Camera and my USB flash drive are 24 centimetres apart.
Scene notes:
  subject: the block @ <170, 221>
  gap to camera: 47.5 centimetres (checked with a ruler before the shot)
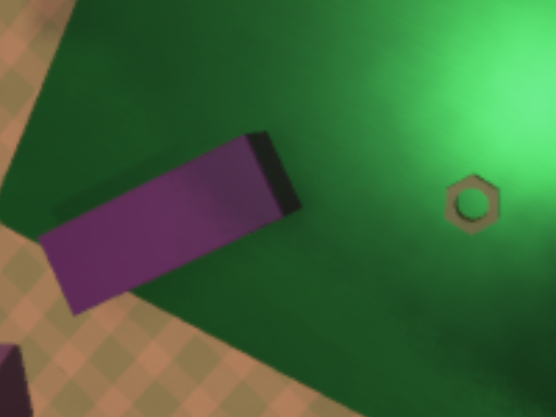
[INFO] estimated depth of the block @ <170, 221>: 47.5 centimetres.
